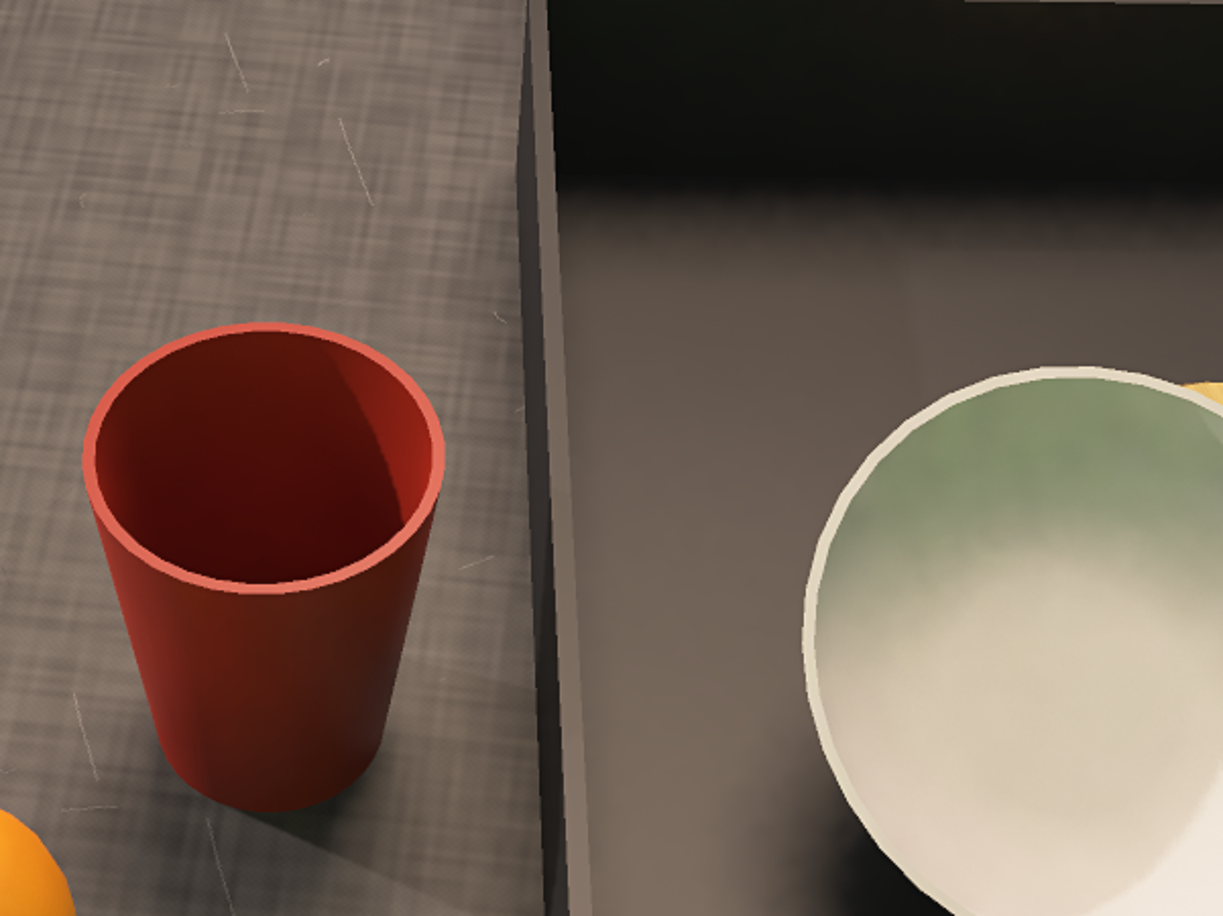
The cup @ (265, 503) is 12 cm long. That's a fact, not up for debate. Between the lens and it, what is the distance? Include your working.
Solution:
True span ≈ 12.0 cm (from the question)
Edges: (225, 326), (356, 778)
Apparent span = √((356 - 225)² + (778 - 326)²) = 471 px
Focal length ≈ 2990 px
Depth = focal length · true span / apparent span = 2990 · 12.0 / 471 = 76.2 cm
